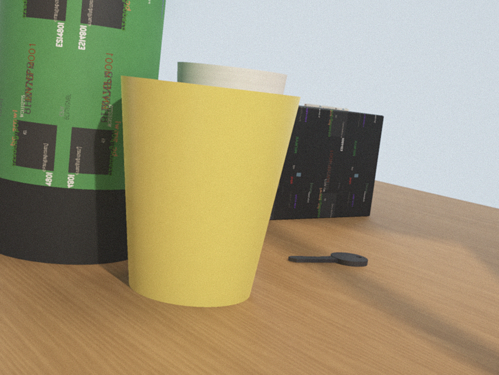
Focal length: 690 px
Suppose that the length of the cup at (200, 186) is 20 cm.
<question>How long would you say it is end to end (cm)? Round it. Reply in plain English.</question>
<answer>The overall length of the cup at (200, 186) works out to 20 cm.</answer>
